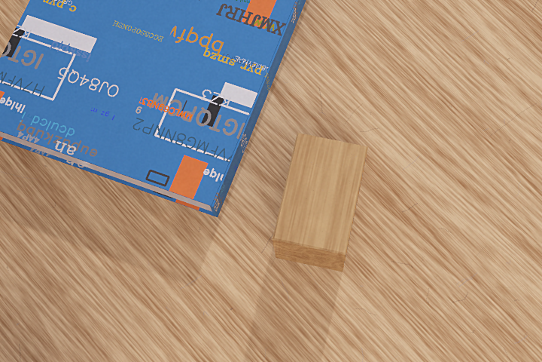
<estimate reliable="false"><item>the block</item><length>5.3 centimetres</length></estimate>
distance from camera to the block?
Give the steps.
True size ≈ 7.0 cm
Edge pixels: (305, 263), (331, 140)
Apparent size = √((331 - 305)² + (263 - 140)²) = 126 px
Focal length ≈ 860 px
Depth = focal length × true size / apparent size = 860 × 7.0 / 126 = 47.8 cm
